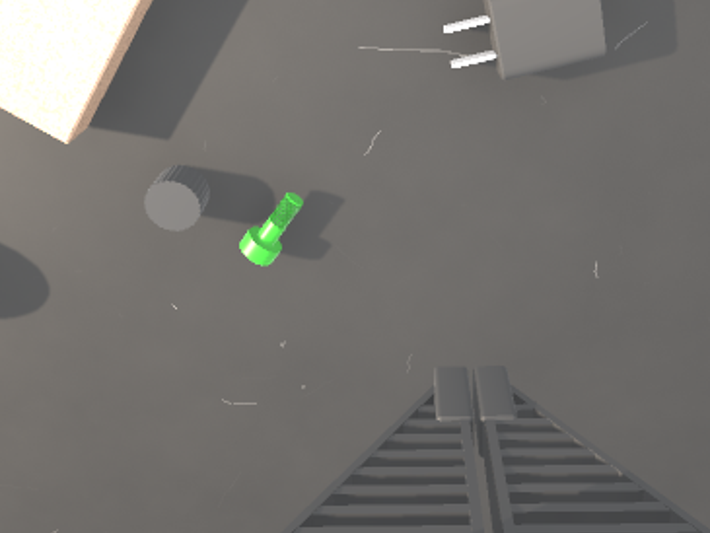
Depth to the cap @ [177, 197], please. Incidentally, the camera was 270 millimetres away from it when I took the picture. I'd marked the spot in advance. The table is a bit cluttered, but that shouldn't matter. 270 millimetres.
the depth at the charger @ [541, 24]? It's 230 millimetres away.
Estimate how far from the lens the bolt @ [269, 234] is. The camera is 282 millimetres from the bolt @ [269, 234].
